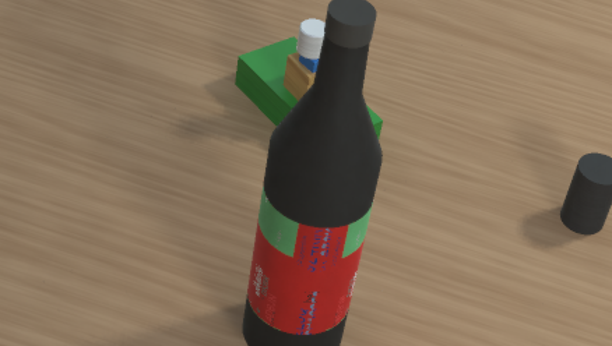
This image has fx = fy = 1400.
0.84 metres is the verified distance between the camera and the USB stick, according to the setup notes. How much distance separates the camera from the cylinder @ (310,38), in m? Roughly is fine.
1.16 metres.
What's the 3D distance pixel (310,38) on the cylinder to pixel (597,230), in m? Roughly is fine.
0.29 metres.
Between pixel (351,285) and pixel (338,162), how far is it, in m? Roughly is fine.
0.13 metres.
